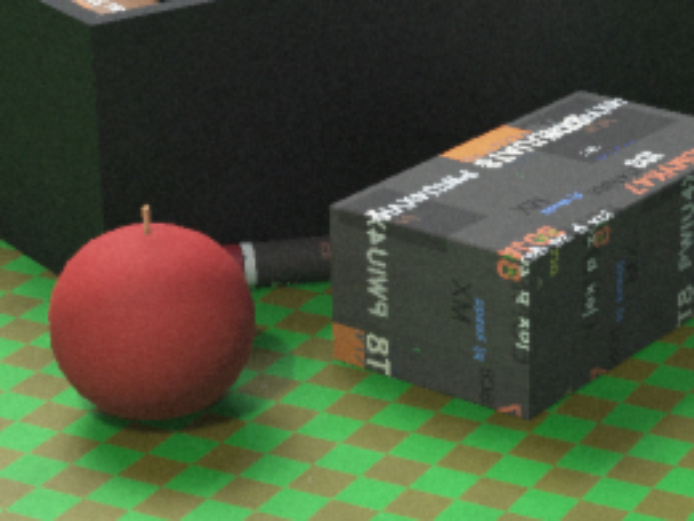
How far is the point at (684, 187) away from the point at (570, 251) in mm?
Around 79 millimeters.
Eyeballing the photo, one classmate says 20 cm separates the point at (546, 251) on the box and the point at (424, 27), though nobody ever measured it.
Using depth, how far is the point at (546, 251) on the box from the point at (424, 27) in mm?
Close to 198 millimeters.
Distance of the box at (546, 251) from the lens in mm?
I'd say 887 millimeters.
